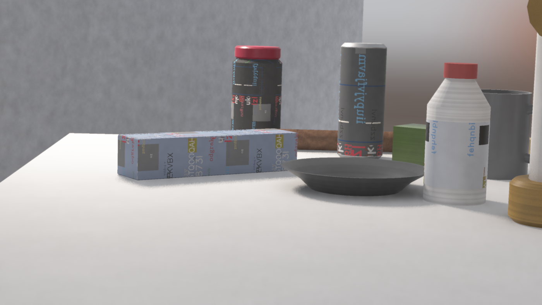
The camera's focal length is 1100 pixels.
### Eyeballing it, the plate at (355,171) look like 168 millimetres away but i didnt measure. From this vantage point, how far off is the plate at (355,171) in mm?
1106 millimetres

